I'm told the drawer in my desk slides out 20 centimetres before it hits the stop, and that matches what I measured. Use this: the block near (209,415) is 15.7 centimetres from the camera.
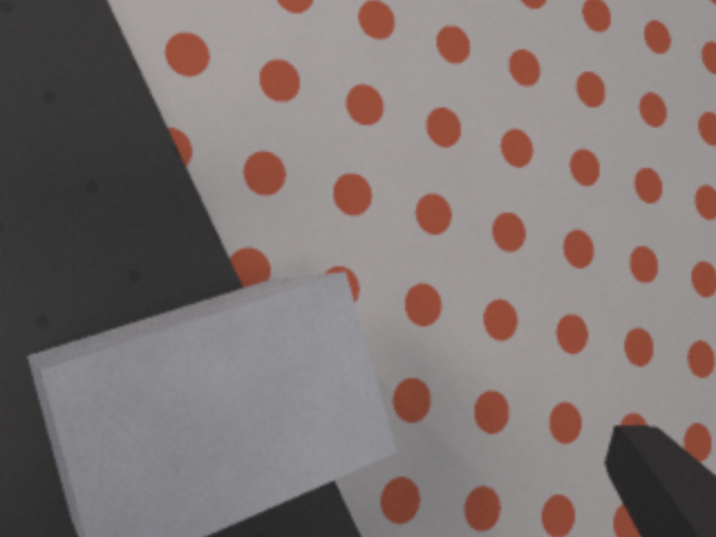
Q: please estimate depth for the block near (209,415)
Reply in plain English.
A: The depth of the block near (209,415) is 15.7 centimetres.
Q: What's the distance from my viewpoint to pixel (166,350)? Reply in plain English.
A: In camera coordinates, pixel (166,350) has a depth of 15.3 centimetres.
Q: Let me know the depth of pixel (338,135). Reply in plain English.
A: The distance between the lens and pixel (338,135) is 22.6 centimetres.
